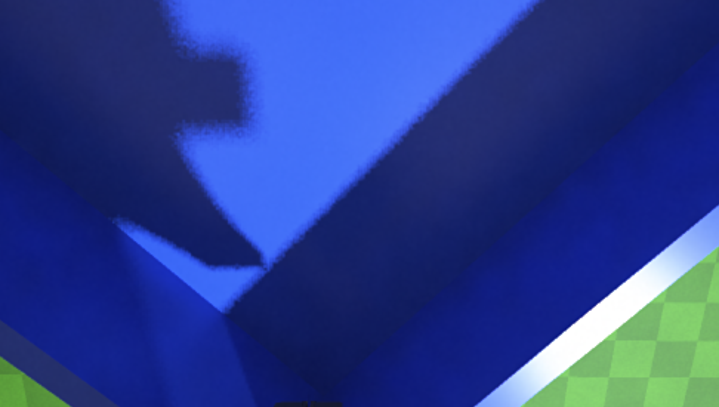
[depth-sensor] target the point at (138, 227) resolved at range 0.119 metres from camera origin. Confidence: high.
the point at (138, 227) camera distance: 0.119 metres
